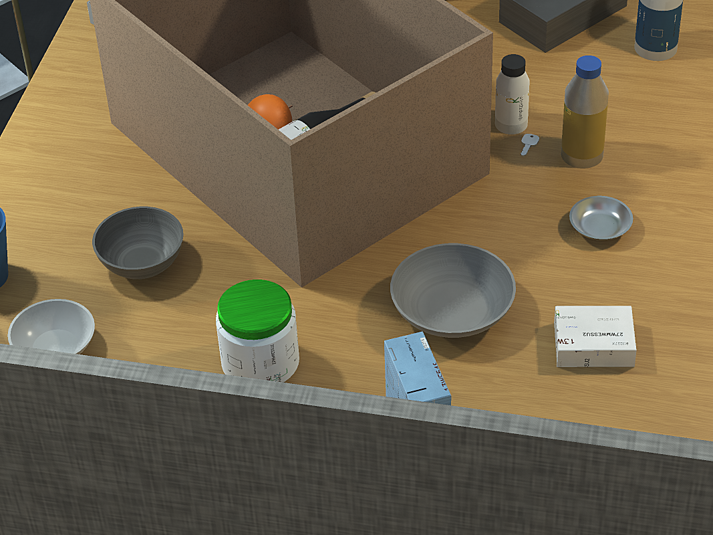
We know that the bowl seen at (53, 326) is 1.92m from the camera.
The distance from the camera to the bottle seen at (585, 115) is 2.02m.
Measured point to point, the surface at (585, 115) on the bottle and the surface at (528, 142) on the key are 0.11m apart.
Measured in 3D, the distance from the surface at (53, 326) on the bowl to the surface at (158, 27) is 0.42m.
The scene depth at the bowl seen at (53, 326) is 1.92m.
